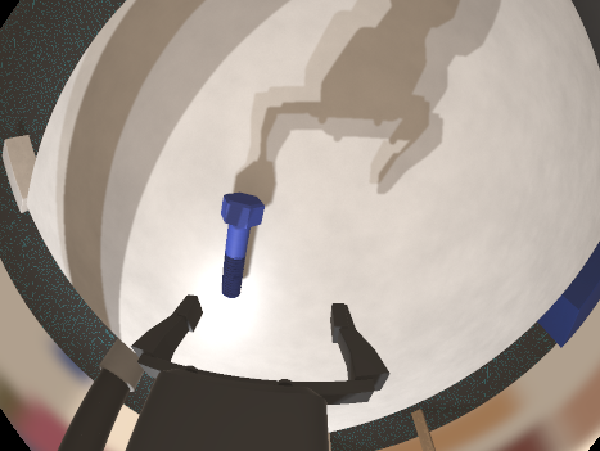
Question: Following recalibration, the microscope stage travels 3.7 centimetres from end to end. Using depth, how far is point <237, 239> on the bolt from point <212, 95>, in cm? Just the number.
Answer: 10

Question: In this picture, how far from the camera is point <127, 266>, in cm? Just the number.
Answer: 18.3

